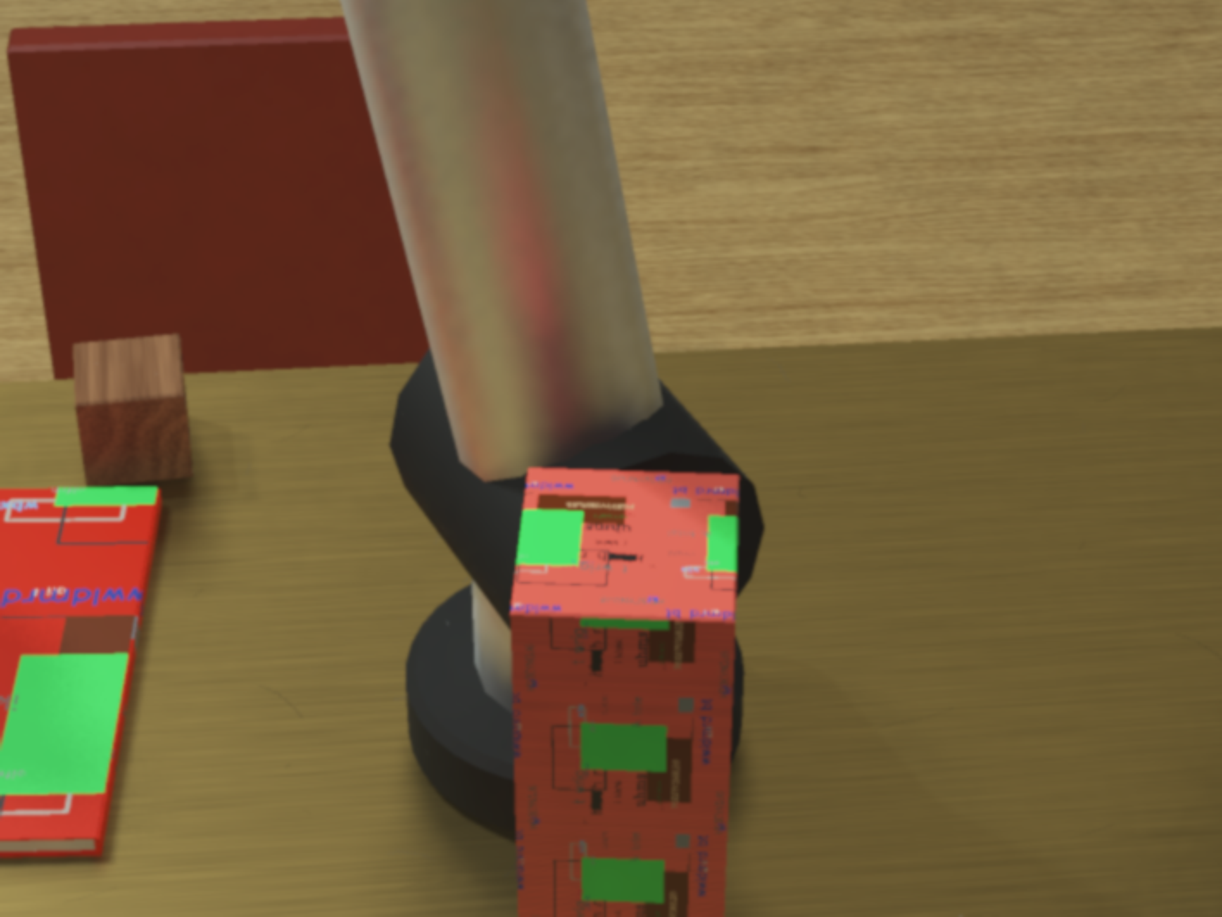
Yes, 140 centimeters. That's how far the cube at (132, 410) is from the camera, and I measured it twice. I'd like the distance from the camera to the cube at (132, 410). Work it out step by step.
Distance = 140.0 cm (your figure)
There's nothing to calculate: the depth is 140.0 cm.
